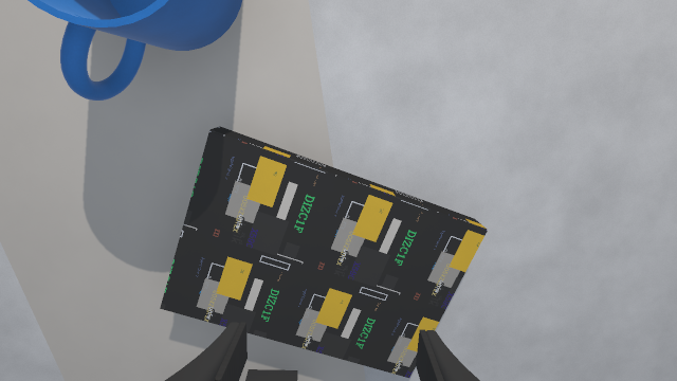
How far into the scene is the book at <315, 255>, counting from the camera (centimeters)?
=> 24.4 centimetres
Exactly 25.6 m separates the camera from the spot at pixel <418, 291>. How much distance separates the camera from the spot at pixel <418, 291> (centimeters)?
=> That 25.6 m doesn't fit this picture. I'd estimate 25.6 centimetres.
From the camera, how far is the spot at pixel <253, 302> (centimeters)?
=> 25.2 centimetres
